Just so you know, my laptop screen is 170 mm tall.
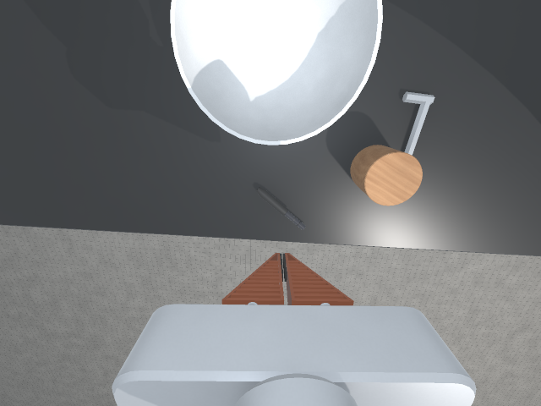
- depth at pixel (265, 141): 182 mm
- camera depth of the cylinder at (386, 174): 194 mm
